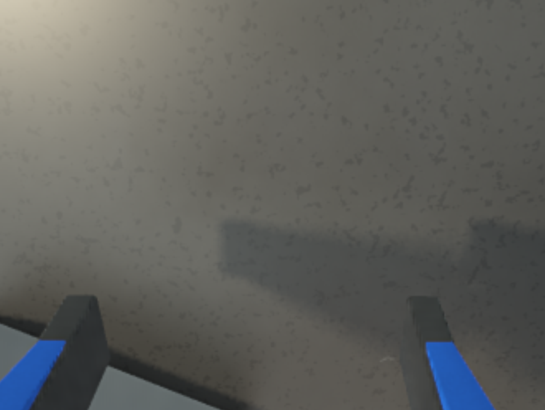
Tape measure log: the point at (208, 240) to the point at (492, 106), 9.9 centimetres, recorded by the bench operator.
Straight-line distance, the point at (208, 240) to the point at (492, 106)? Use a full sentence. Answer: Between the point at (208, 240) and the point at (492, 106), the distance is 9.9 centimetres.
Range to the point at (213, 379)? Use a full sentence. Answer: The point at (213, 379) has a depth from the camera of 20.2 centimetres.
